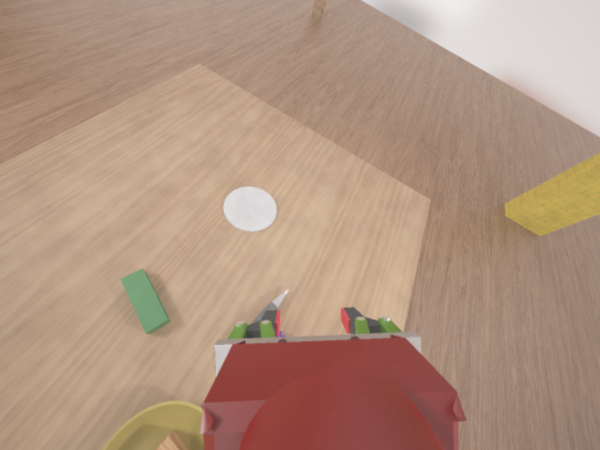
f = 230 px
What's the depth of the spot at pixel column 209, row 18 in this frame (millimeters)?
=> 2016 millimeters
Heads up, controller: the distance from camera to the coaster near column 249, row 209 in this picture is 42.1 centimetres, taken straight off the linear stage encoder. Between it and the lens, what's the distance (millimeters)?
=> 421 millimeters
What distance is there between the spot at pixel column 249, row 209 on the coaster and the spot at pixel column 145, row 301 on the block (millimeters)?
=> 207 millimeters
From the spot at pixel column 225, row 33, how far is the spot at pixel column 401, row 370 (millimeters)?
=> 2620 millimeters
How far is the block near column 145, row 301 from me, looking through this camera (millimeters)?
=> 300 millimeters
